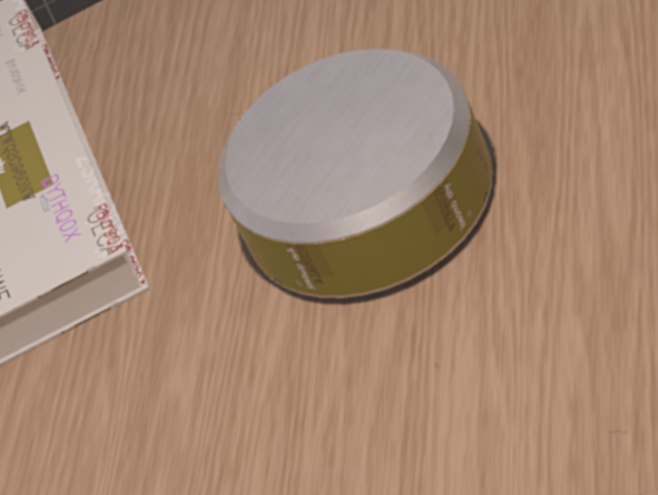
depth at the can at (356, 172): 62.7 centimeters
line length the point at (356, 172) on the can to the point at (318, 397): 7.1 centimeters
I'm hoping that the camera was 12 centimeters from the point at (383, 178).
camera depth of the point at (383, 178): 62.1 centimeters
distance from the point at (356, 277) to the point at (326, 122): 5.4 centimeters
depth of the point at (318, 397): 61.8 centimeters
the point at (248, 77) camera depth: 73.3 centimeters
